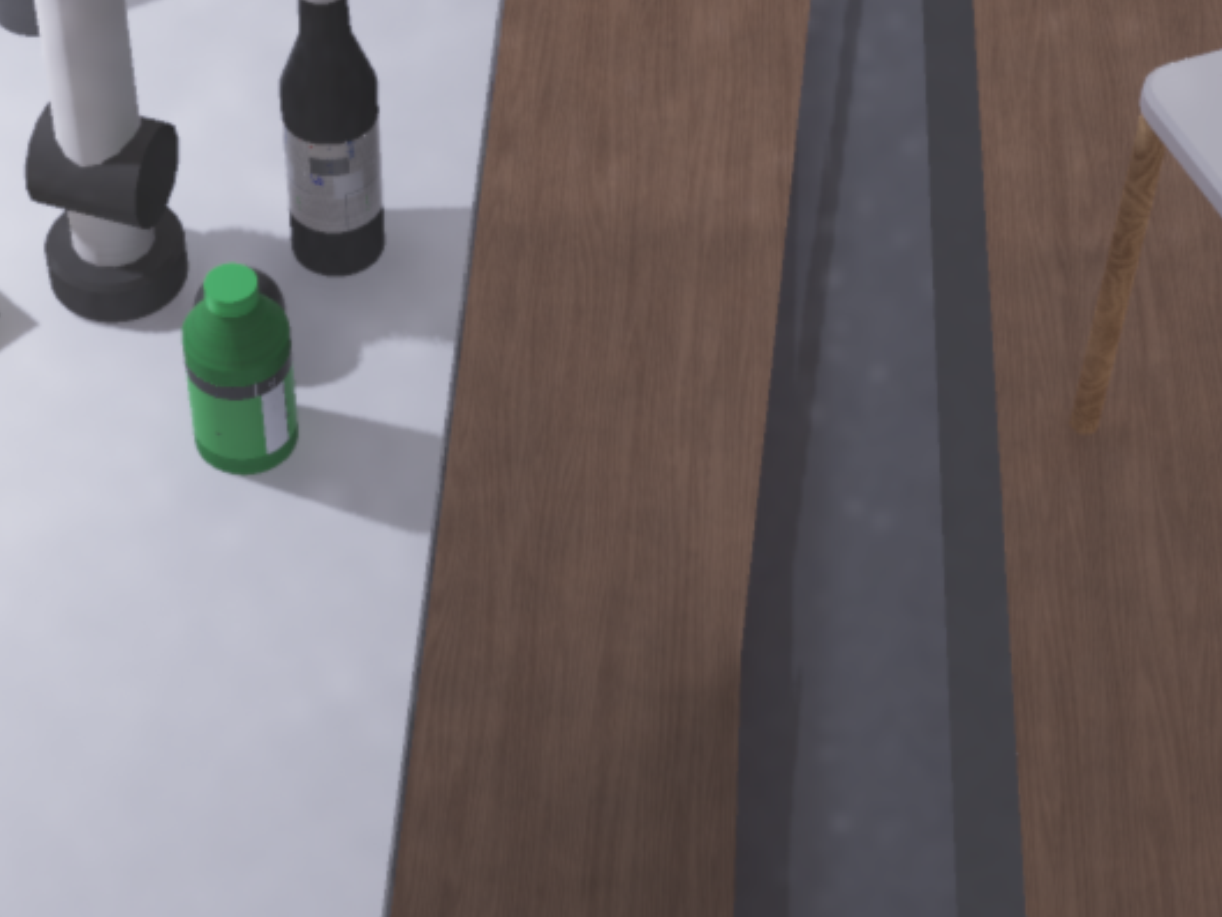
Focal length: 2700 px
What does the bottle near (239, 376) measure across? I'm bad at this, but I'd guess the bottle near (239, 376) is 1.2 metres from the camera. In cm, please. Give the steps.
Depth ≈ 154.5 cm
Endpoints: (187, 374), (293, 364)
Size in pixels = √((293 - 187)² + (374 - 364)²) = 106 px
Real size = depth · size in pixels / focal length = 154.5 · 106 / 2700 = 6.1 cm
